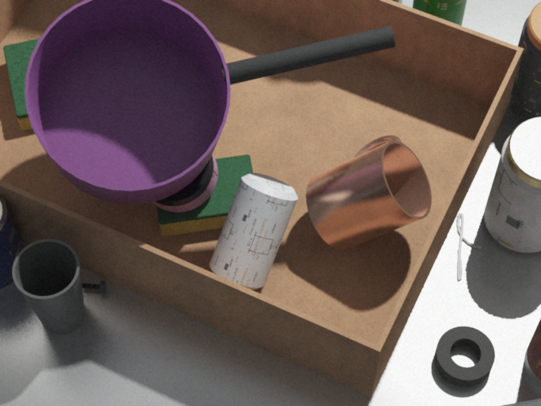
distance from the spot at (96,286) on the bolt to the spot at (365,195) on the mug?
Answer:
~30.9 centimetres
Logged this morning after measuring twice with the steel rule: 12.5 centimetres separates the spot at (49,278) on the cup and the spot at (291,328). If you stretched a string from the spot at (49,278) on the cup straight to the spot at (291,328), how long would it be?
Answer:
12.5 centimetres
